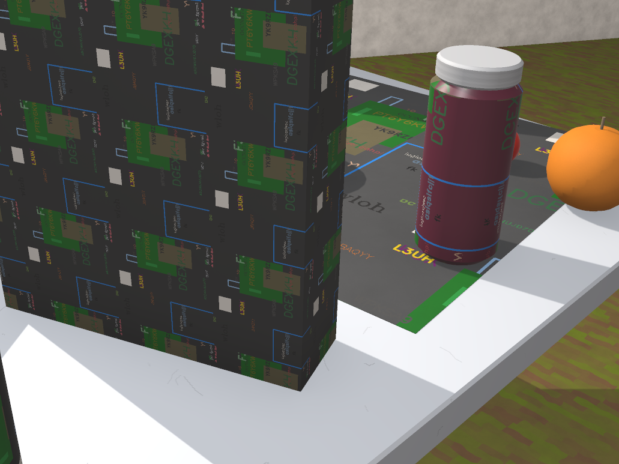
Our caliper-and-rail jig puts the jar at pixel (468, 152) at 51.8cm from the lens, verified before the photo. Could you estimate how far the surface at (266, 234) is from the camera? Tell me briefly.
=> Relative to the camera, the surface at (266, 234) sits at a depth of 40cm.
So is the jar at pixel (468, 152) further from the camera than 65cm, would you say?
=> Nope
